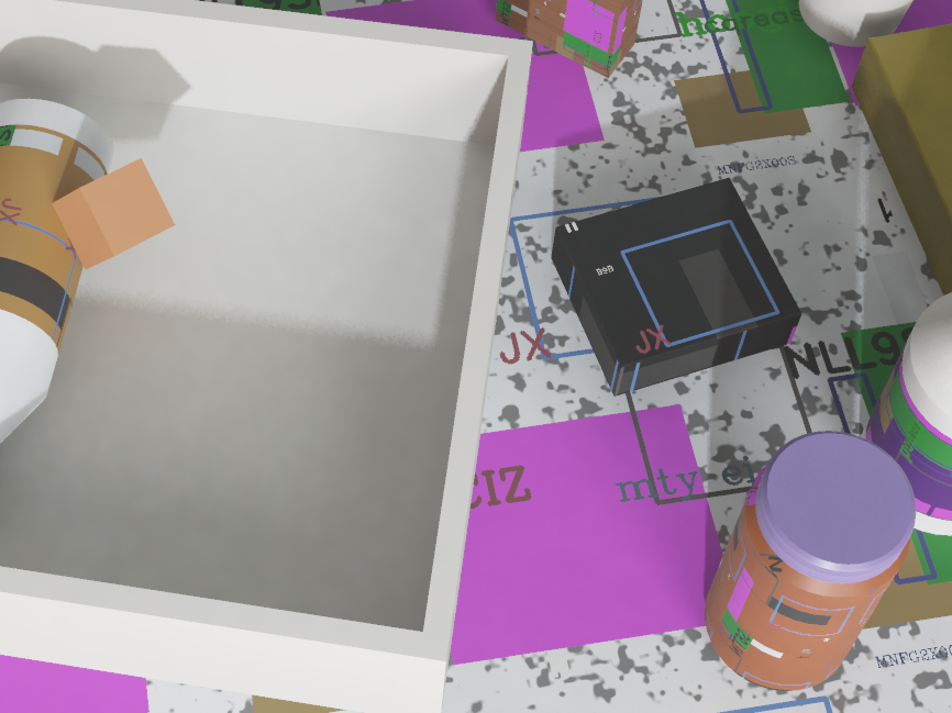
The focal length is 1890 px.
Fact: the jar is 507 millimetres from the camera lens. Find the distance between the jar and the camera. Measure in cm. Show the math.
Depth ~ 50.7 cm (from the question)
No estimate is needed, so the answer is 50.7 cm.
